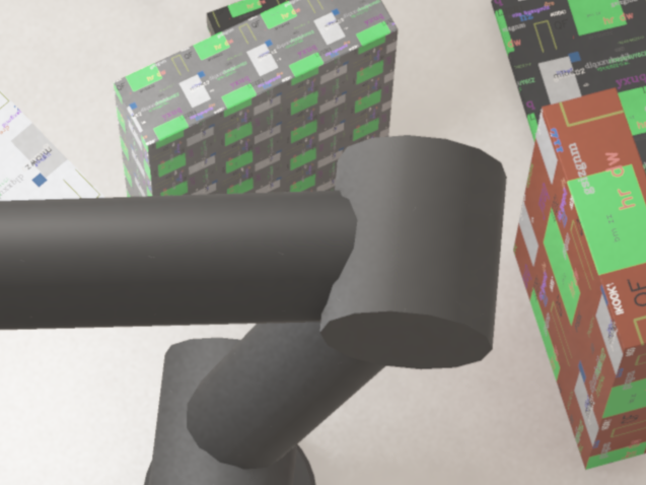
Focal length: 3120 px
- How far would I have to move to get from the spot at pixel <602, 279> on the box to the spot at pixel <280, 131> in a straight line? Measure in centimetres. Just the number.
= 28
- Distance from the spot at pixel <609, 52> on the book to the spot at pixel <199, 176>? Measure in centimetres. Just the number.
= 42
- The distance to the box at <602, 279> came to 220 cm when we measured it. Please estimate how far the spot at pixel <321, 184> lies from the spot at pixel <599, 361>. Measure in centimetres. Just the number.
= 31
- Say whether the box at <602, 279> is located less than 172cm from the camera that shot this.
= No.
